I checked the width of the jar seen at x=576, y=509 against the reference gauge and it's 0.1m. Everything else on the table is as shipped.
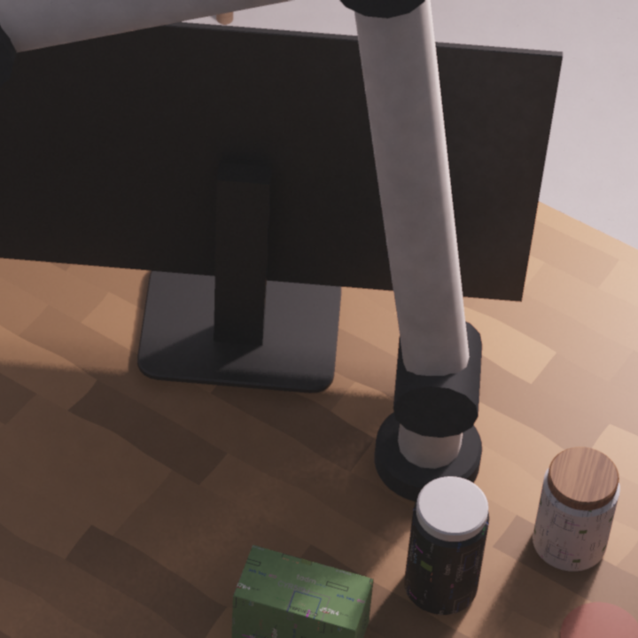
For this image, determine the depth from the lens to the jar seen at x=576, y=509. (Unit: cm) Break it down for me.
Physical span ≈ 10.0 cm (as stated)
Edges: (540, 500), (613, 517)
Span in pixels = sqrt((613 - 540)^2 + (517 - 500)^2) = 75 px
Focal length ≈ 2570 px
Depth = focal length * physical span / span in pixels = 2570 * 10.0 / 75 = 342.7 cm
